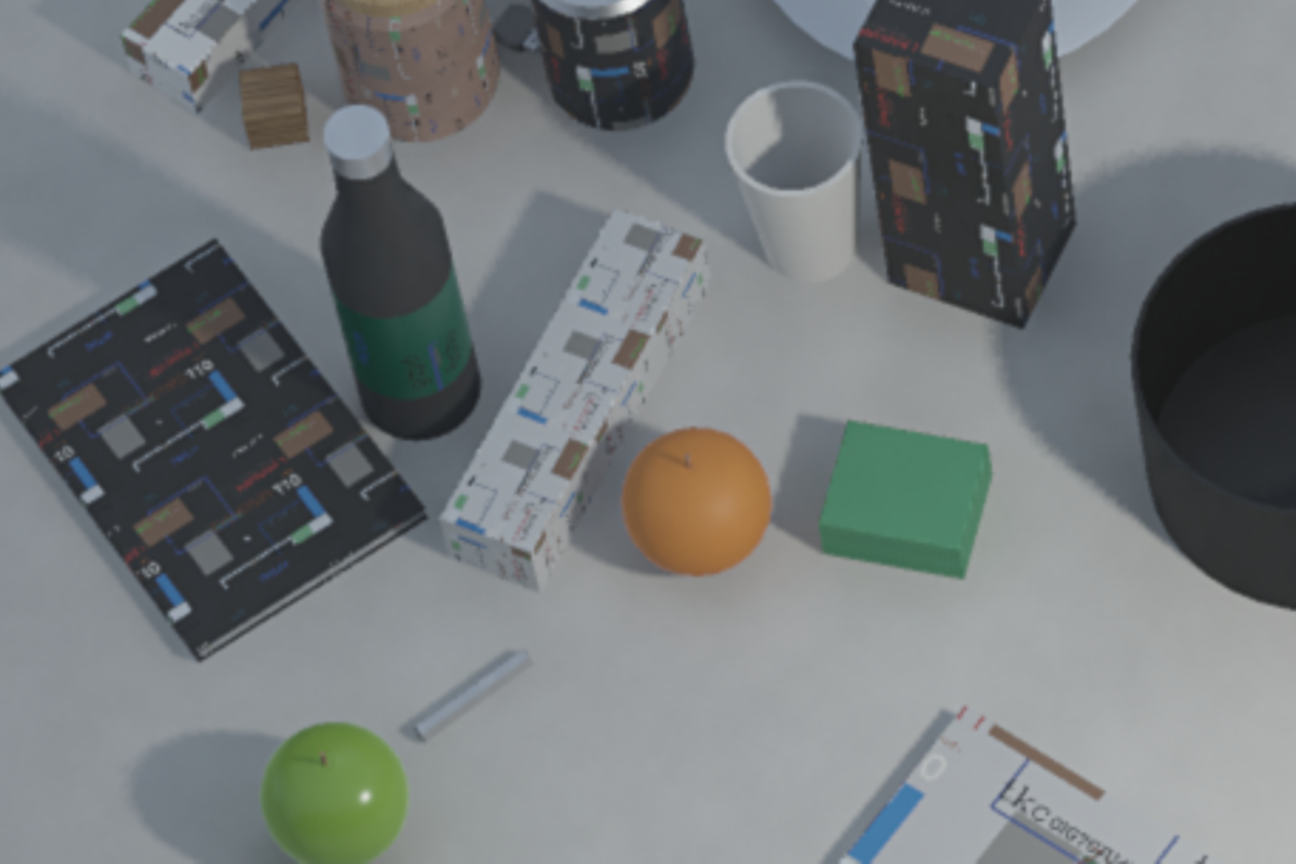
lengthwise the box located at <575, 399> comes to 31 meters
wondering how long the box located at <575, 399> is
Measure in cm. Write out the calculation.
31 meters can't be right, so I'll go by the picture.
Distance ≈ 363.4 cm
Opposite edges: (481, 570), (670, 227)
Apparent span = √((670 − 481)² + (570 − 227)²) = 392 px
Focal length ≈ 7580 px
Physical span = distance × apparent span ÷ focal length = 363.4 × 392 ÷ 7580 = 18.8 cm
